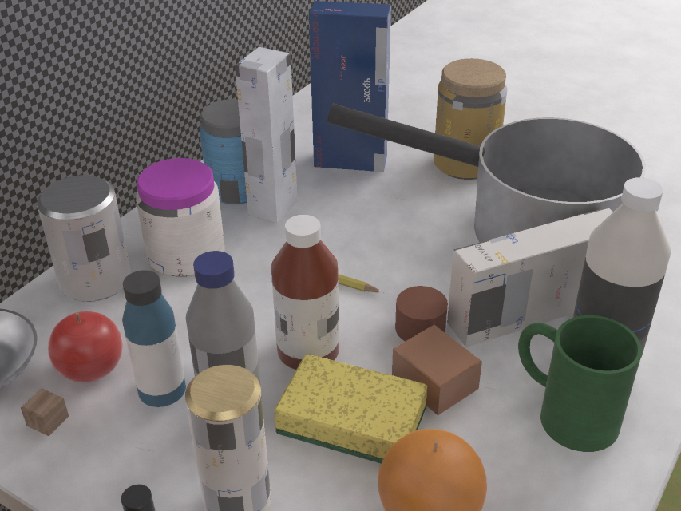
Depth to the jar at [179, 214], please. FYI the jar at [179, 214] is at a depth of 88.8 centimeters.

88.8 centimeters

